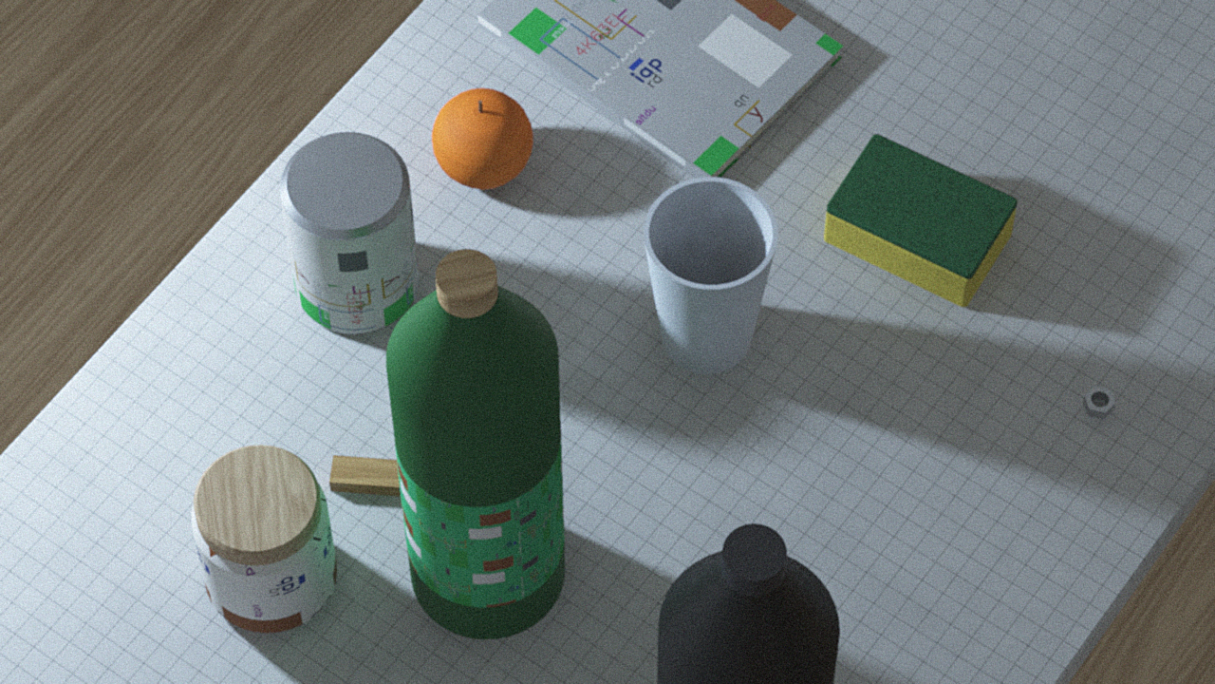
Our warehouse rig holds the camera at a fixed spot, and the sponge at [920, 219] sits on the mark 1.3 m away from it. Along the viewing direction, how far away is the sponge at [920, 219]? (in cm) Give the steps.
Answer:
Distance from the camera ≈ 130.0 cm (given)
There's nothing to calculate: the depth is 130.0 cm.
